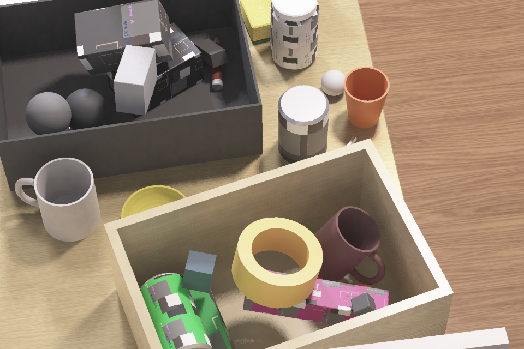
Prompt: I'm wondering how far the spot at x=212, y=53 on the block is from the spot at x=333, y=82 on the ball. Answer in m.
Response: Roughly 0.19m in a straight line.

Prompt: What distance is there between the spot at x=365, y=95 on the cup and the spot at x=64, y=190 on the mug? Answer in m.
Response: I get 0.48m.

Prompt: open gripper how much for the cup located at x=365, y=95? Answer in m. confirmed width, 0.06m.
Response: The answer is 0.06m.

